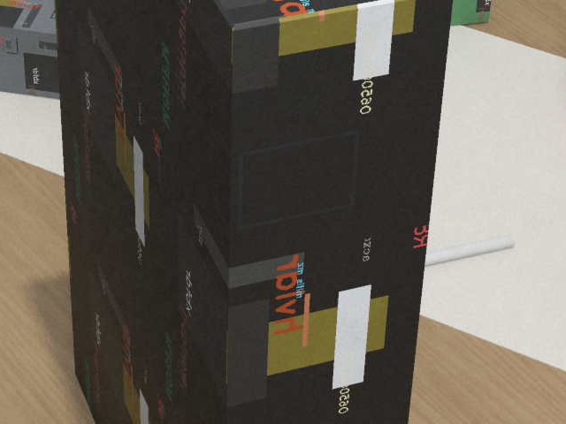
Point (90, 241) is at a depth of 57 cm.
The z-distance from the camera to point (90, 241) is 57 cm.
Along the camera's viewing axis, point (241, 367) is 44 cm out.
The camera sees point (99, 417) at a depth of 61.7 cm.
